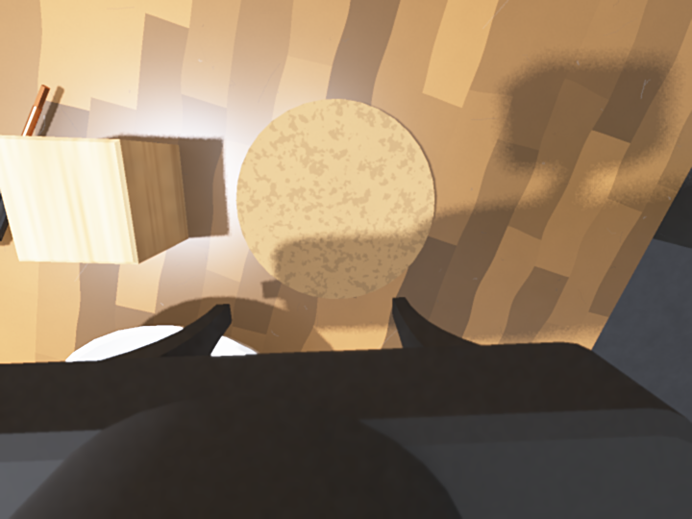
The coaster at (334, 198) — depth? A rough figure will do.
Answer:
6 inches
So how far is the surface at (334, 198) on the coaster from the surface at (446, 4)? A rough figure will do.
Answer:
4 inches
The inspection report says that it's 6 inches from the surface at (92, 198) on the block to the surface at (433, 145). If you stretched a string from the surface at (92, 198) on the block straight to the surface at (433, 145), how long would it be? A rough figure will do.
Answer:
6 inches
